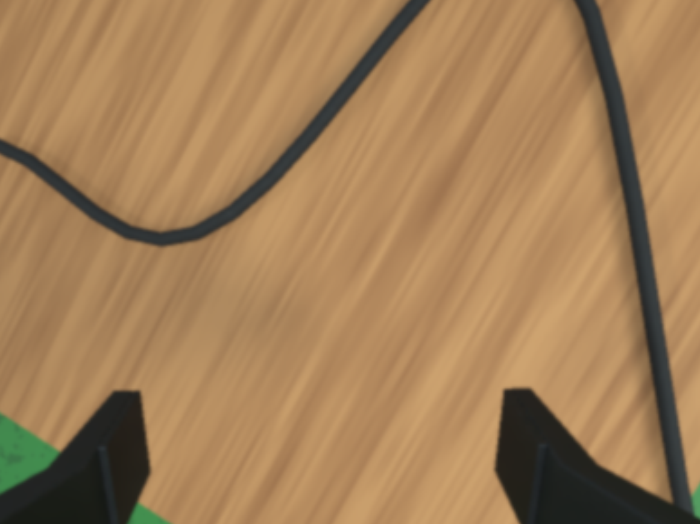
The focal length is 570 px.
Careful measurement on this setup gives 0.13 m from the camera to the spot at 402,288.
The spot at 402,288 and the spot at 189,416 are 0.06 m apart.
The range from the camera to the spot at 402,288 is 0.13 m.
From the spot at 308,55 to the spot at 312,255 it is 0.05 m.
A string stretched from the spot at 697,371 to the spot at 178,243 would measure 0.12 m.
